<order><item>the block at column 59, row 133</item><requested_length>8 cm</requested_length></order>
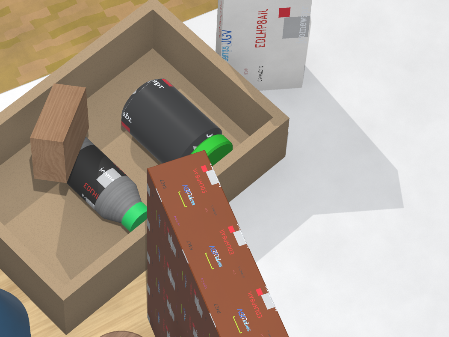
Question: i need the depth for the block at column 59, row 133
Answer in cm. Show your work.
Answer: Actual size ~ 10.1 cm
Opposite edges: (40, 179), (78, 86)
Apparent size = sqrt((78 - 40)**2 + (179 - 86)**2) = 100 px
Focal length ~ 2100 px
Depth = focal length * actual size / apparent size = 2100 * 10.1 / 100 = 212.1 cm
